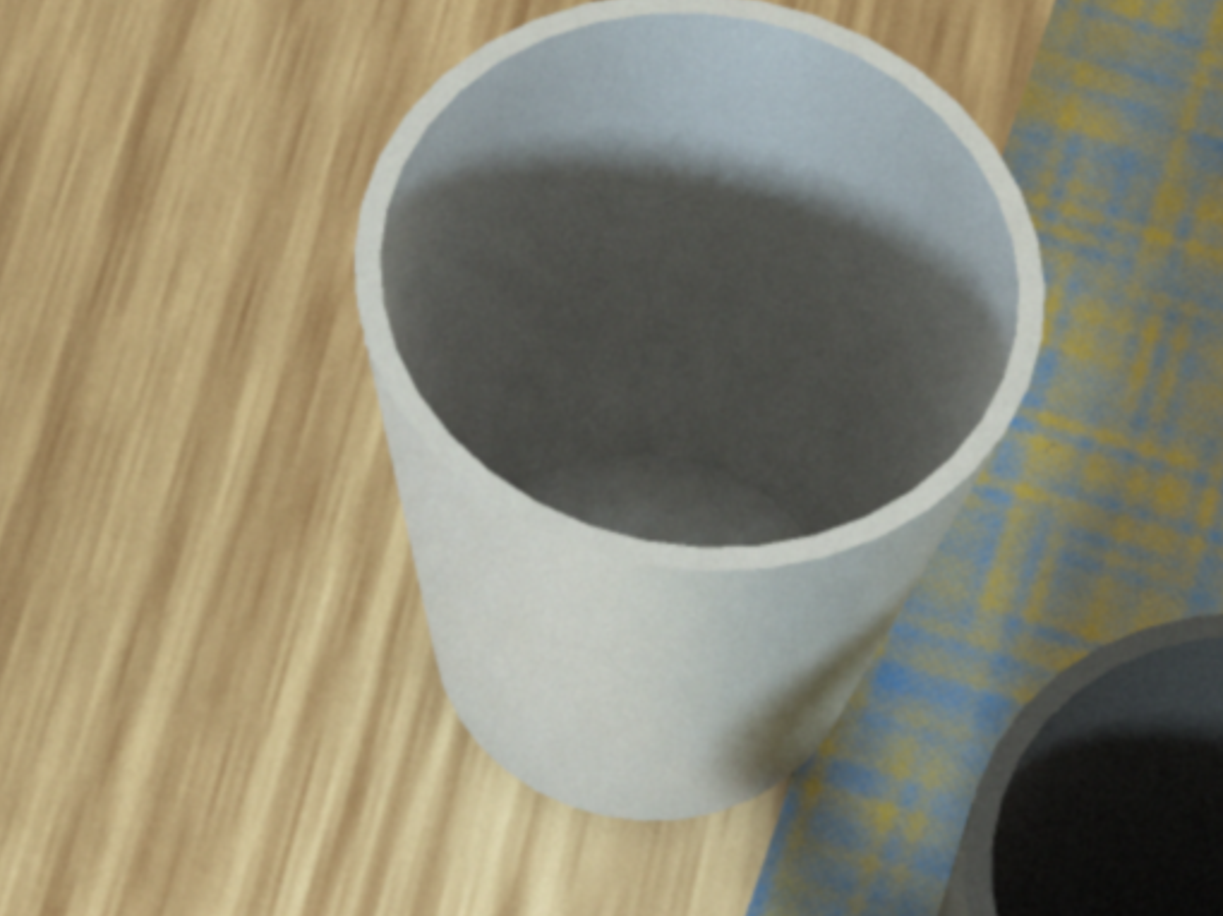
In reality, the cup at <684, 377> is 7.9 centimeters wide.
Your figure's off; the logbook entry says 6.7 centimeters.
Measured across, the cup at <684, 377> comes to 6.7 centimeters.
